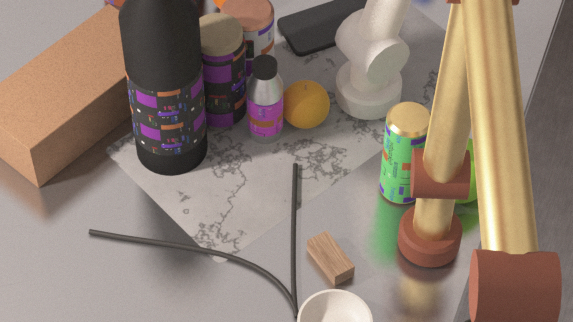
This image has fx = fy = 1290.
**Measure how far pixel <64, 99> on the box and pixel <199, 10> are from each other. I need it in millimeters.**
About 278 millimetres

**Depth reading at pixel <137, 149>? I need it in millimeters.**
About 1569 millimetres

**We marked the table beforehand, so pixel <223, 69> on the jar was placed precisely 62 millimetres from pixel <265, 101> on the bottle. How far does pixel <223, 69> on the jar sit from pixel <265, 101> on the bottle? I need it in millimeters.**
62 millimetres

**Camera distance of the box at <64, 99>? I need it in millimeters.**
About 1540 millimetres

